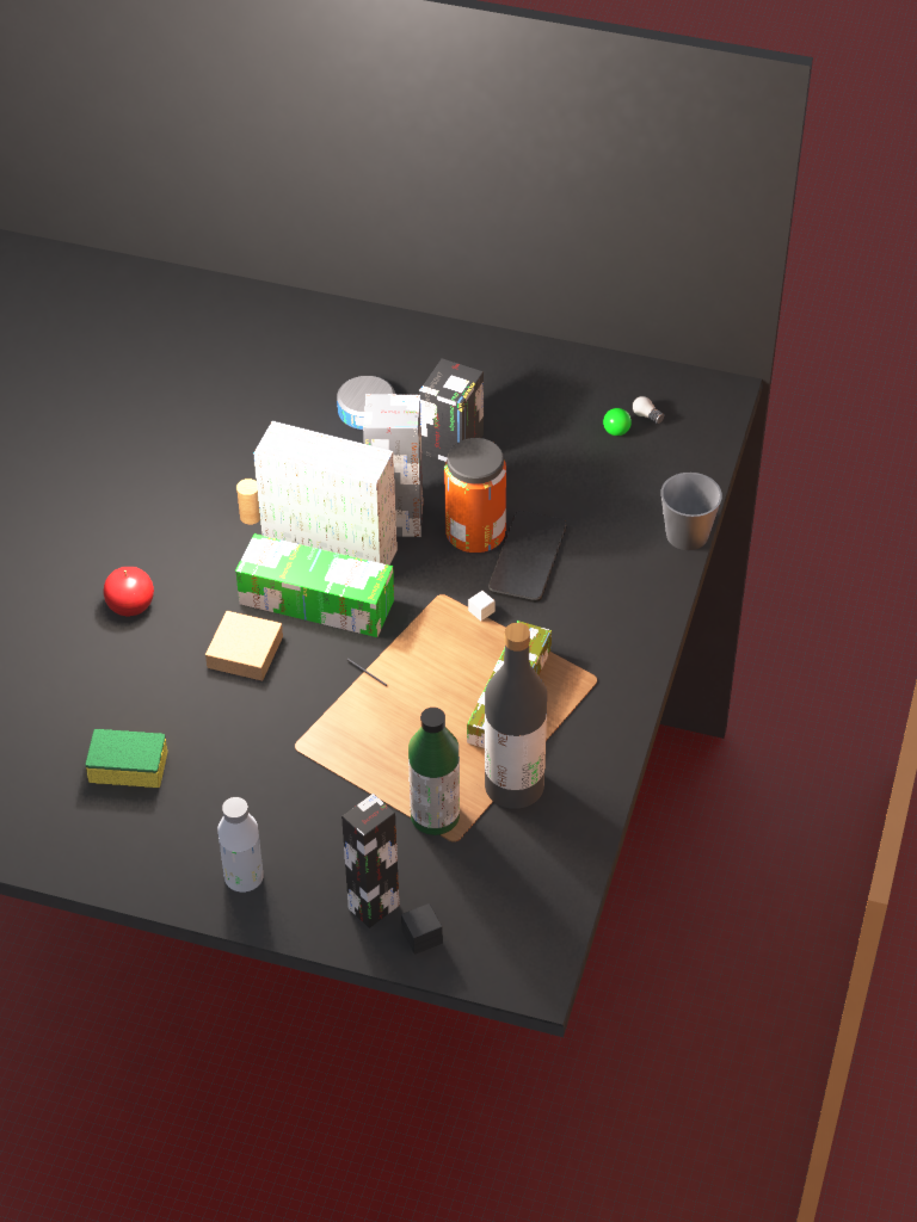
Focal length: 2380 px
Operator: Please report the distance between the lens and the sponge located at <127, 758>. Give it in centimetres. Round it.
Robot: About 302 centimeters.
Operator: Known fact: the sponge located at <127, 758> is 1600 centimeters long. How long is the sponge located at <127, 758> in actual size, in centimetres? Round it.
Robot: It looks closer to 10 centimeters, so I'd double-check that 1600 centimeters.
